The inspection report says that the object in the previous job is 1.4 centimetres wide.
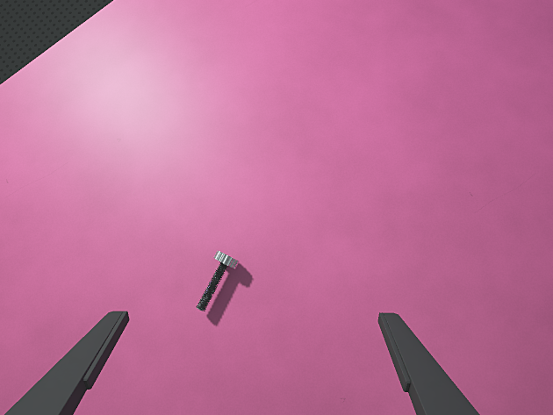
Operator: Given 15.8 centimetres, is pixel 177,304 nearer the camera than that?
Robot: nope
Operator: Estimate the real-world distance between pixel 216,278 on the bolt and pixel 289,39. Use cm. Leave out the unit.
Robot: 17
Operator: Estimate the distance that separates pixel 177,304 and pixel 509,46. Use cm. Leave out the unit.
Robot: 27.2
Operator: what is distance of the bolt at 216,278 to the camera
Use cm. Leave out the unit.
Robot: 18.9
